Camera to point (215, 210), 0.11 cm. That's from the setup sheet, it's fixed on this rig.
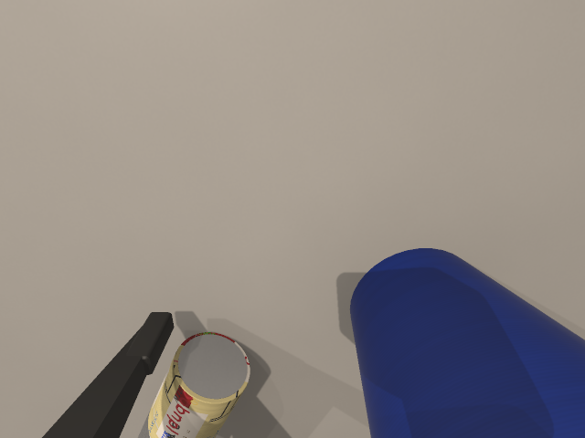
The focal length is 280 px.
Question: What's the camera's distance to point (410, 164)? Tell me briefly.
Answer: Roughly 8.3 cm.

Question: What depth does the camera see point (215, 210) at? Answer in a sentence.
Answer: Roughly 8.6 cm. The 0.11 cm figure must have the wrong number or unit.

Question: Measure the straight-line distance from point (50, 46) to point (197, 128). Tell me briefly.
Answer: Approximately 3.8 cm.

